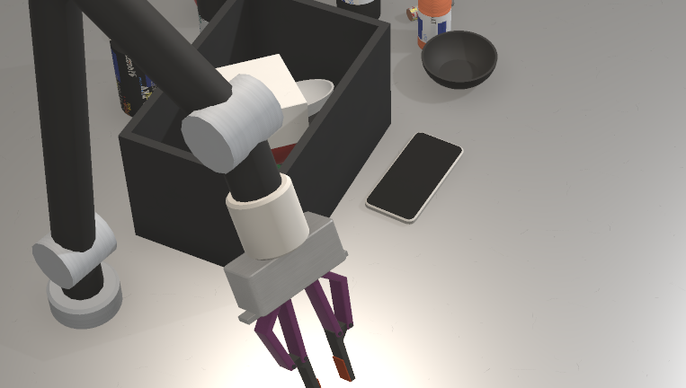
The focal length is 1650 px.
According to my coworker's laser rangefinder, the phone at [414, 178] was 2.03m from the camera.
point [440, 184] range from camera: 2.02m.
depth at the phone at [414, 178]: 2.03m.
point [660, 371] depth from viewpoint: 1.83m.
